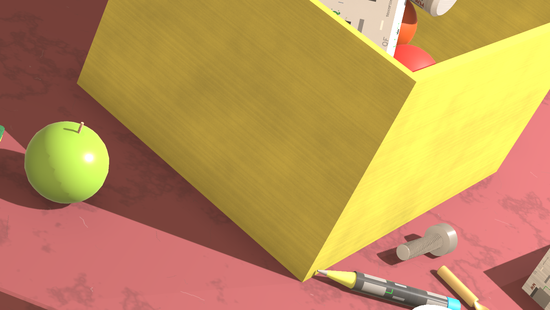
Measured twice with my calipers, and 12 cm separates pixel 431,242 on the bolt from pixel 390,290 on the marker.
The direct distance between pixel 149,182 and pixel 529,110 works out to 56.4 cm.
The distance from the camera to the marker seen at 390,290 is 128.2 cm.
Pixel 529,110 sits 156.4 cm from the camera.
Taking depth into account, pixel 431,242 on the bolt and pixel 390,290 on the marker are 12 cm apart.
